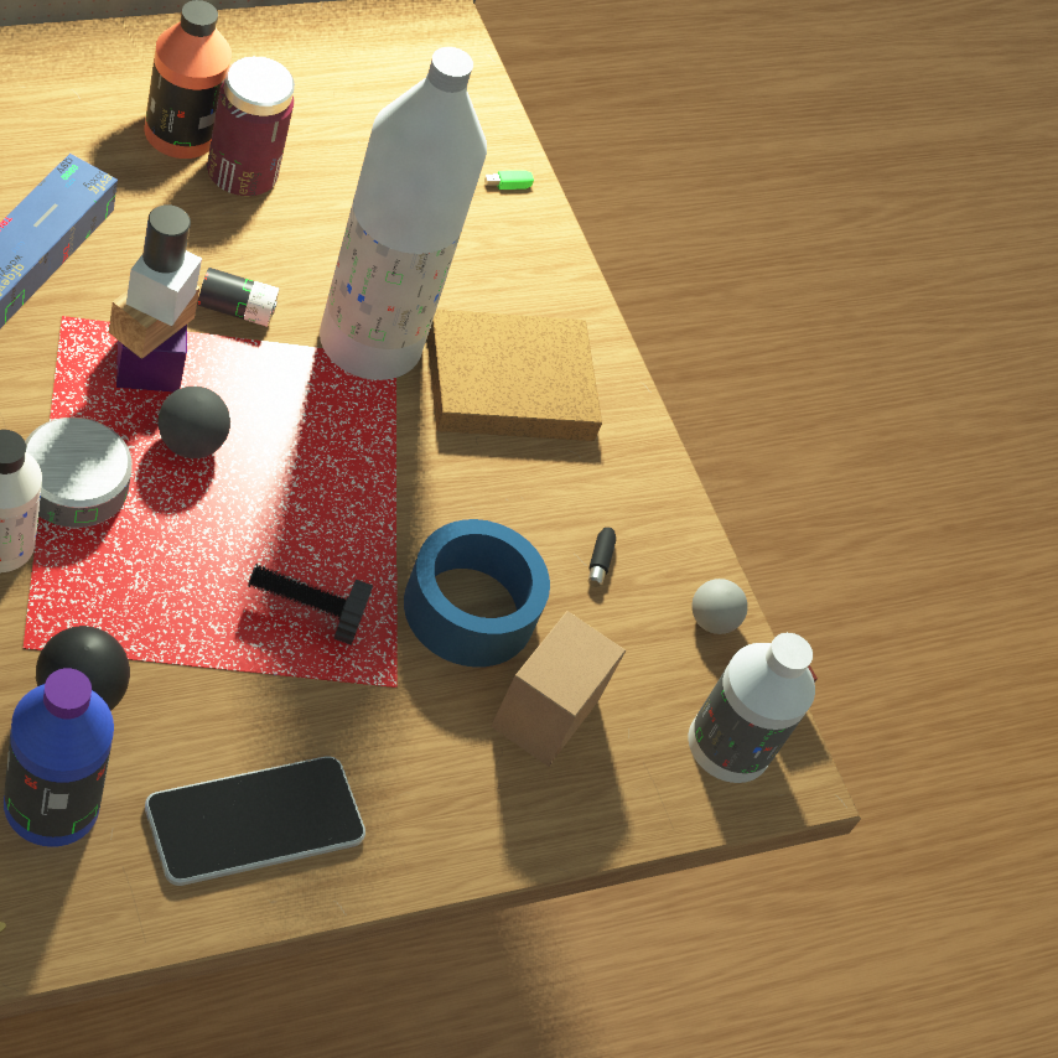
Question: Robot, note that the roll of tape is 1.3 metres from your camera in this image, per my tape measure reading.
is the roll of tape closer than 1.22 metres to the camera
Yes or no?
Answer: No

